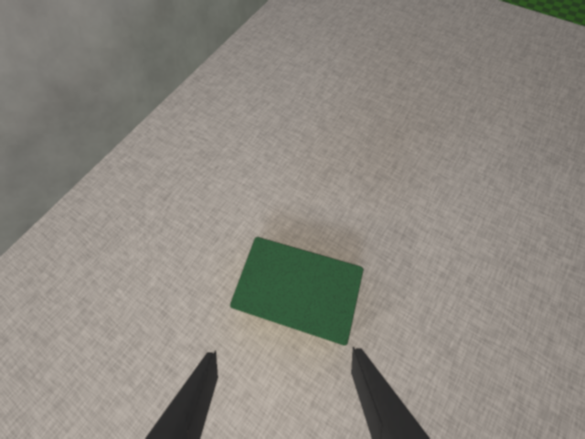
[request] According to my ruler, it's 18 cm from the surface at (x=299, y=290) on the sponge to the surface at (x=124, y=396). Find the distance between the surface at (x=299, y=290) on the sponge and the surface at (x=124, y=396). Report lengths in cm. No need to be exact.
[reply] 18 cm
